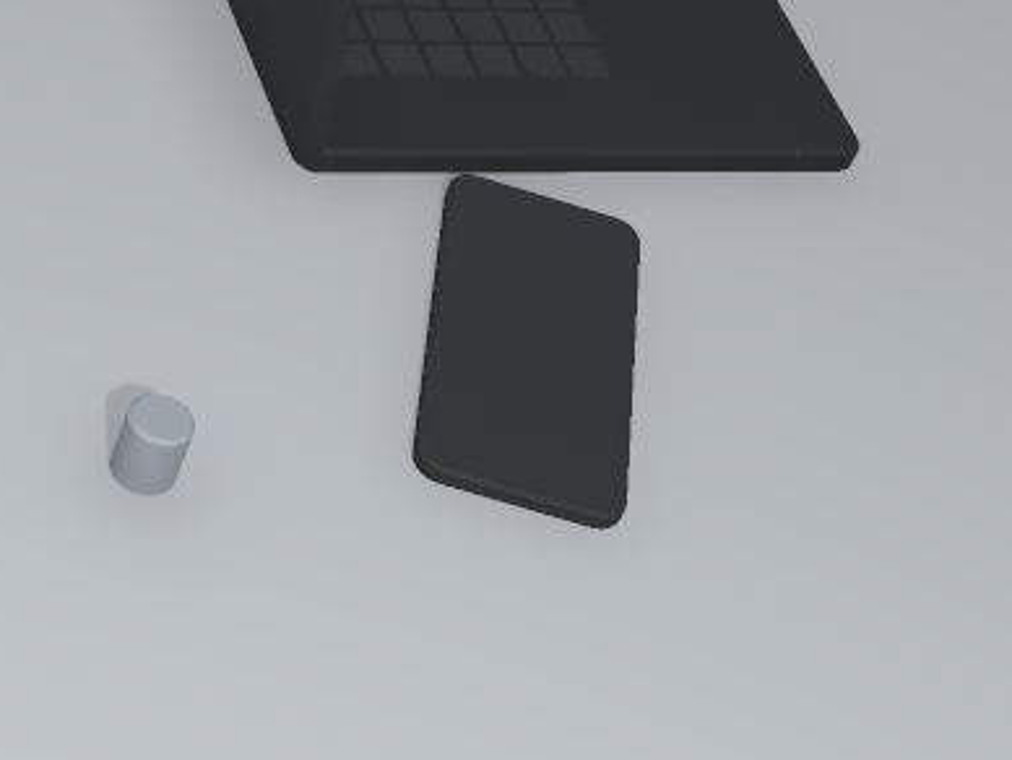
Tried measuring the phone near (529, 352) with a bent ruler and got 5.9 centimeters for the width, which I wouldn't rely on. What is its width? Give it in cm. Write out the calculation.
Depth ≈ 98.8 cm
Edges: (429, 338), (633, 364)
Size in pixels = √((633 − 429)² + (364 − 338)²) = 206 px
Focal length ≈ 2940 px
Actual size = depth × size in pixels / focal length = 98.8 × 206 / 2940 = 6.9 cm
